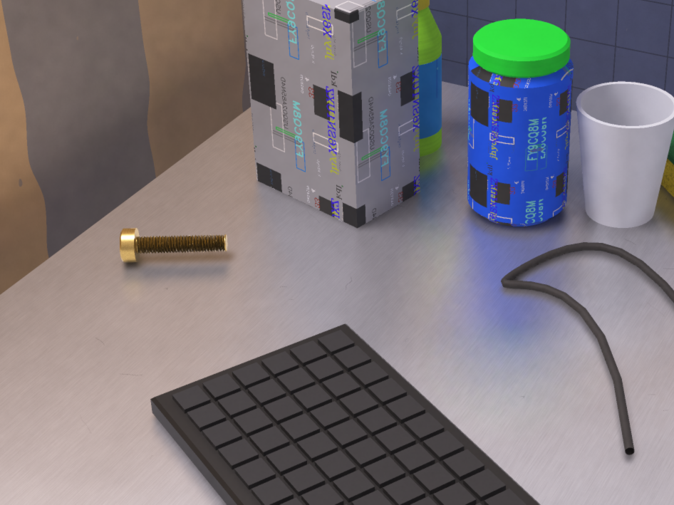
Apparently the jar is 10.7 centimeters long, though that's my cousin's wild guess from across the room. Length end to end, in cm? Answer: approx. 14.1 centimeters
